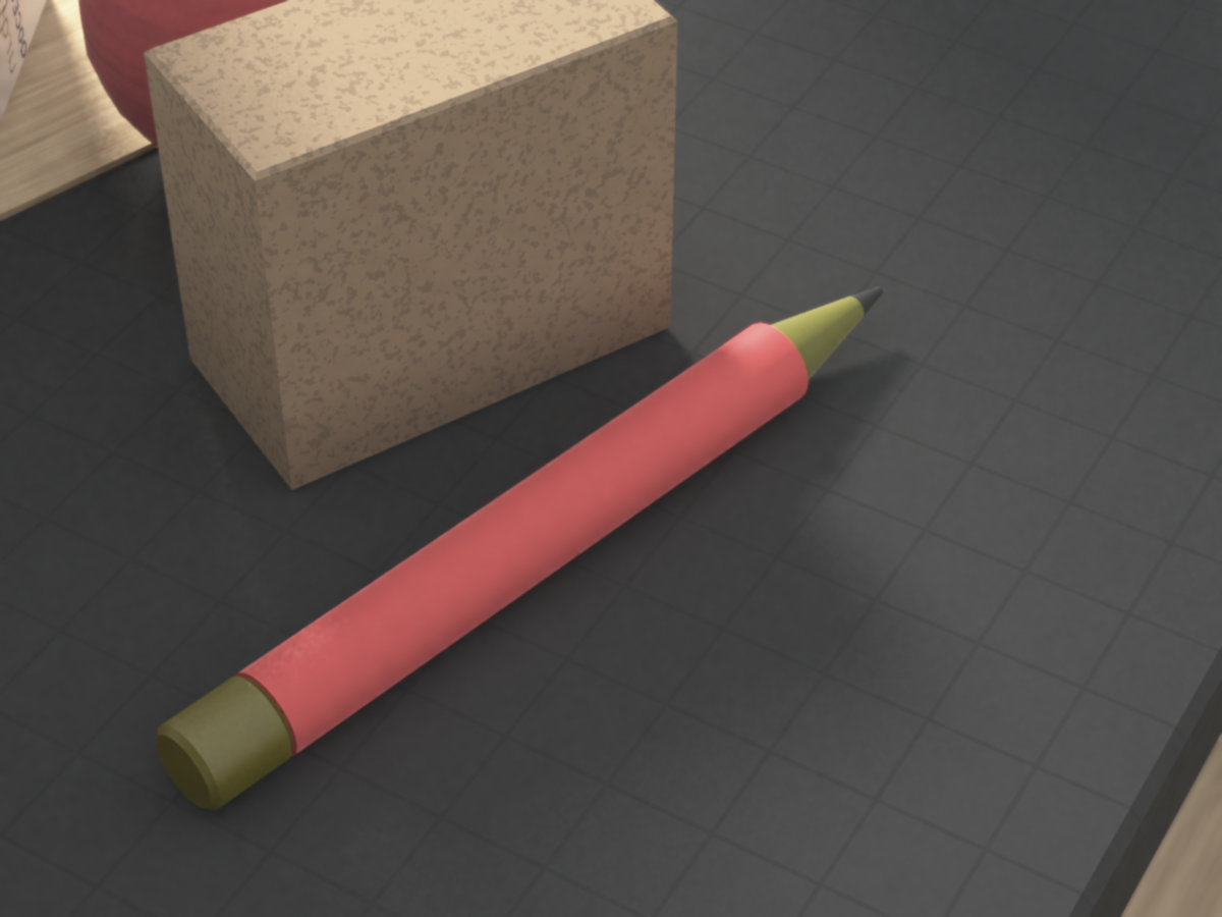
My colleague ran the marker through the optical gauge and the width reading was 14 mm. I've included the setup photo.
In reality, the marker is 14 mm wide.
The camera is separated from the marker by 391 mm.
